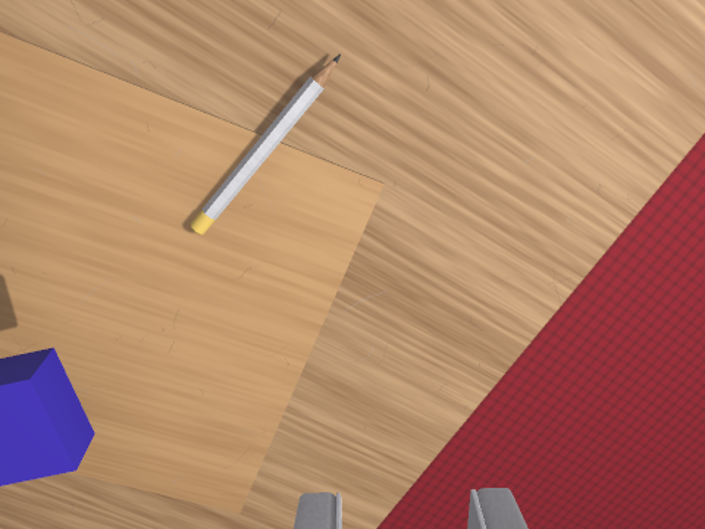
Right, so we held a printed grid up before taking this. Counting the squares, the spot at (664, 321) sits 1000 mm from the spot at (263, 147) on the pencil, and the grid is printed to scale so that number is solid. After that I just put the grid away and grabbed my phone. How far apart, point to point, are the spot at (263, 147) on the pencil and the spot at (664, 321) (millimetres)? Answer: 1000 mm
